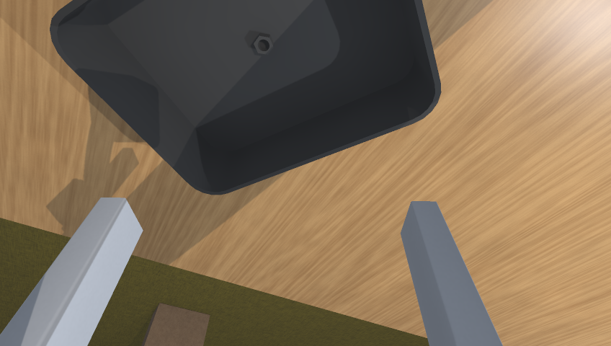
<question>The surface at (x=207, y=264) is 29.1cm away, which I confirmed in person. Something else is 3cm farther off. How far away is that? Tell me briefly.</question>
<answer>It works out to 32.1cm.</answer>
